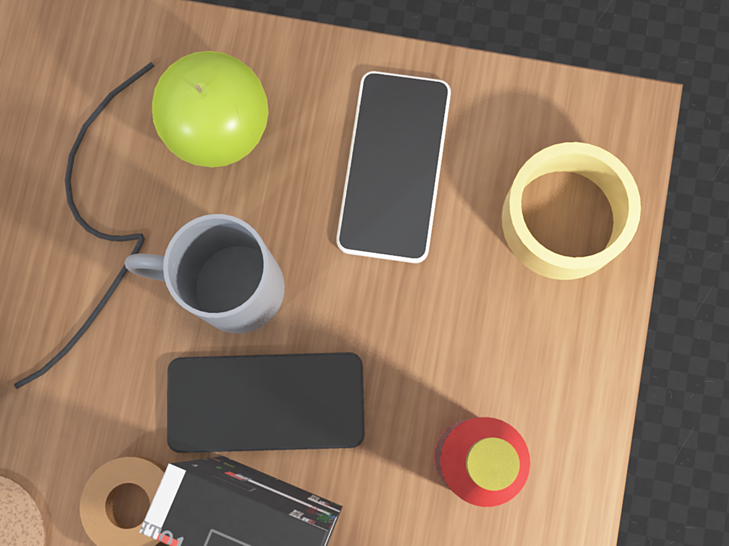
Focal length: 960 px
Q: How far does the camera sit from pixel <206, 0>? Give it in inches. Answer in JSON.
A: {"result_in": 63}
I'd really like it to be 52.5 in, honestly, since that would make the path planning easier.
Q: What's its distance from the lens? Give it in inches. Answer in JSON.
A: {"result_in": 63}
